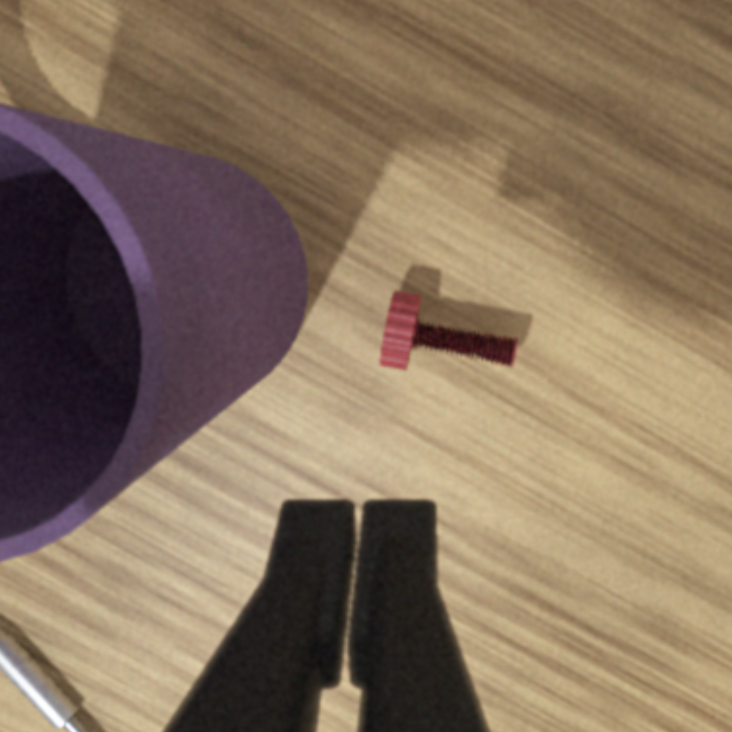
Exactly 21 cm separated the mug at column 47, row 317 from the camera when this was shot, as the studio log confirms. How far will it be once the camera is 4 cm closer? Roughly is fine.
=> 17 cm
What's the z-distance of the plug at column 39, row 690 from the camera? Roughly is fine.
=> 24 cm
